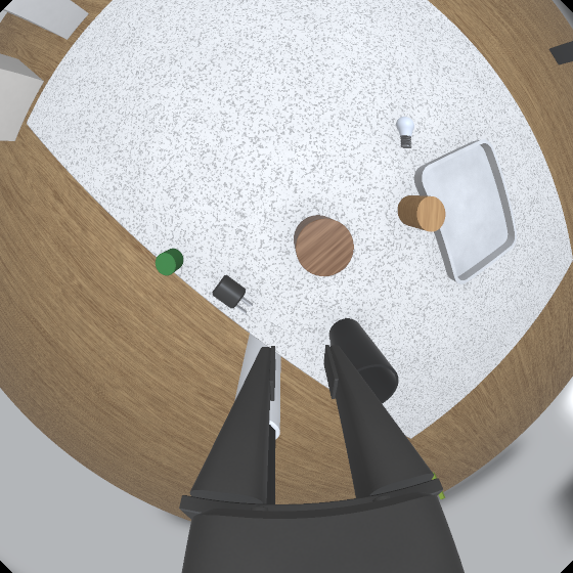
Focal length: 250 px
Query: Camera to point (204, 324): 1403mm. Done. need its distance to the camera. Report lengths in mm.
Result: 1403mm
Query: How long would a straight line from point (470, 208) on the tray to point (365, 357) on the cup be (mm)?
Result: 295mm
